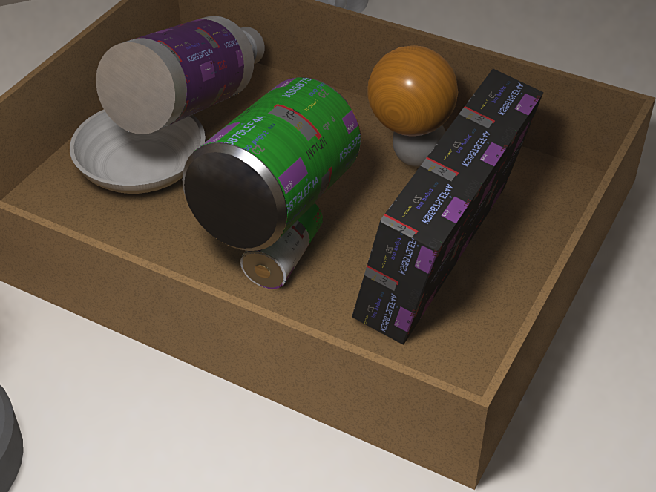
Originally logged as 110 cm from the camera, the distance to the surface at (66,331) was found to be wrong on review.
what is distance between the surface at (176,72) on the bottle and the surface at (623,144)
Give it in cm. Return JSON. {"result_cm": 29.7}
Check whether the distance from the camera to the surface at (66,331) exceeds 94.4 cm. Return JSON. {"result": false}
